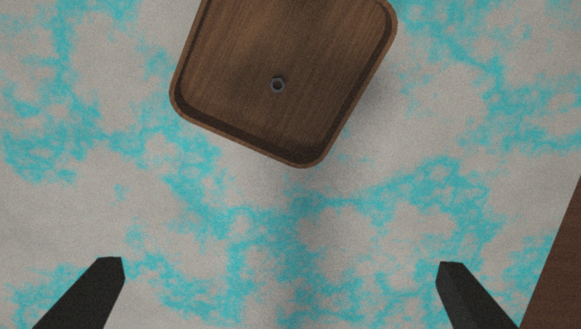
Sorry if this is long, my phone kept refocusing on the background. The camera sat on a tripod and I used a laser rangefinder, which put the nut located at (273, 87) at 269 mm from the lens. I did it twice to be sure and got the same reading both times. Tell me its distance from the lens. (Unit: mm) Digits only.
269

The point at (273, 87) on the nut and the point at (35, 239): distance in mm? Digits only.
226

